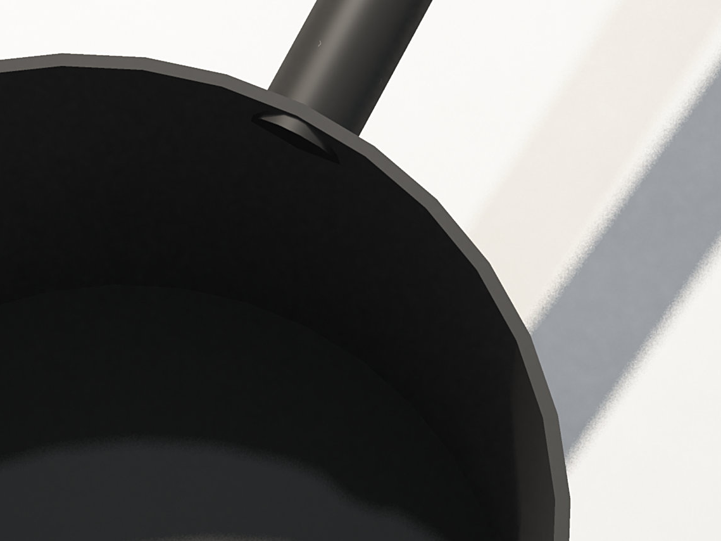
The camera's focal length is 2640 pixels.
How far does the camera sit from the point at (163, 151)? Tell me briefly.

The distance from the camera to the point at (163, 151) is 0.58 m.

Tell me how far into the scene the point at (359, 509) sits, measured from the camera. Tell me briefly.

The depth of the point at (359, 509) is 0.625 m.

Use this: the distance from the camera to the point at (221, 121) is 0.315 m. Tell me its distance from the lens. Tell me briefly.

The z-distance from the camera to the point at (221, 121) is 0.315 m.

